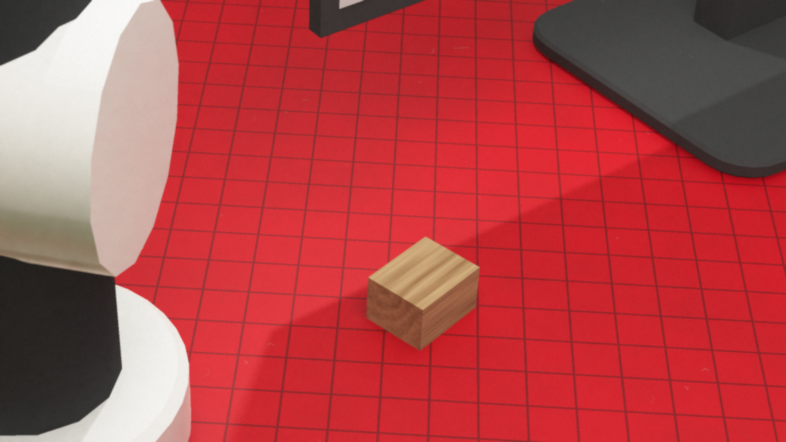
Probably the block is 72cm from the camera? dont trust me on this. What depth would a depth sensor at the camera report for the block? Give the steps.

Real span ≈ 4.6 cm
Edge pixels: (379, 325), (464, 259)
Span in pixels = √((464 - 379)² + (325 - 259)²) = 108 px
Focal length ≈ 1590 px
Distance = focal length × real span / span in pixels = 1590 × 4.6 / 108 = 67.7 cm
